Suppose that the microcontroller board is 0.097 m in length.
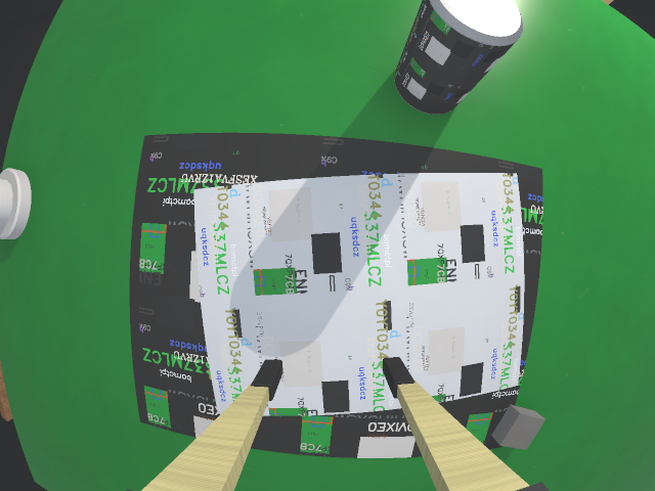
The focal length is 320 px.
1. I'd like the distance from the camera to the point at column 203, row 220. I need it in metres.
Approximately 0.258 m.
